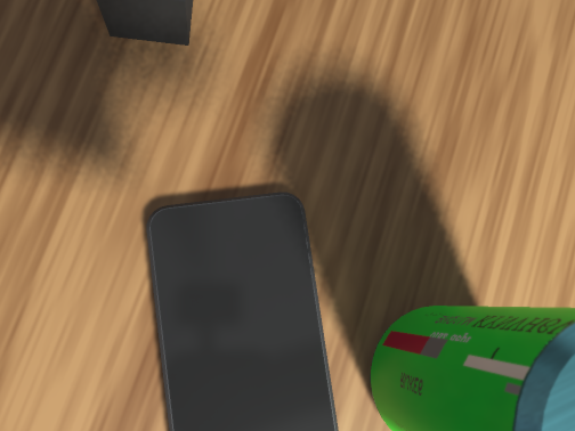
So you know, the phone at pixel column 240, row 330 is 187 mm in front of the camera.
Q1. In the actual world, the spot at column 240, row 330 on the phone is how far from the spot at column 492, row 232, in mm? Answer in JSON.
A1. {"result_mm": 112}

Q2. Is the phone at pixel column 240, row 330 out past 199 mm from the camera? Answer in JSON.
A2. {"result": false}

